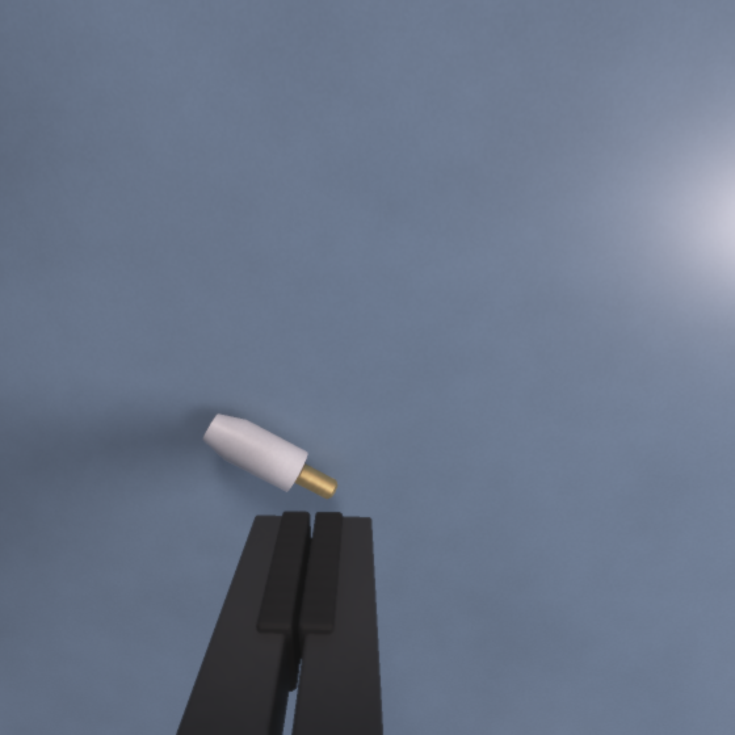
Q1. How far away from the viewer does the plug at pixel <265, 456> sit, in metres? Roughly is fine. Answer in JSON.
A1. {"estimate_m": 0.12}

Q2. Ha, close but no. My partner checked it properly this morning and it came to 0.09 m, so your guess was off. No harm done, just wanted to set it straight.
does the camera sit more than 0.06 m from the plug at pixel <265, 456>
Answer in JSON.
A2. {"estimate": true}

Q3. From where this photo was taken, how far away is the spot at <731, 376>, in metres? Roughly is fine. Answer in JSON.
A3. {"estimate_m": 0.09}

